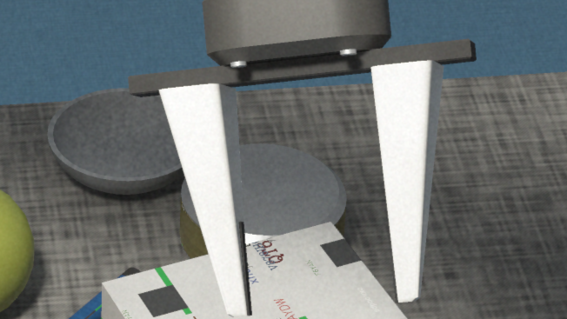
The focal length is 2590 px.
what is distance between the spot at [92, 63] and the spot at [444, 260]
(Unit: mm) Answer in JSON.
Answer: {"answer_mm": 1332}
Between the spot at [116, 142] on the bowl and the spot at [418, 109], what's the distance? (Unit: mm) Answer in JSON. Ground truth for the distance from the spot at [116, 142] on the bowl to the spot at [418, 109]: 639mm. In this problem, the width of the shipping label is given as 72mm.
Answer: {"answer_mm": 639}
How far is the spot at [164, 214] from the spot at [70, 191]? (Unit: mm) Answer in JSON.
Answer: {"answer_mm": 54}
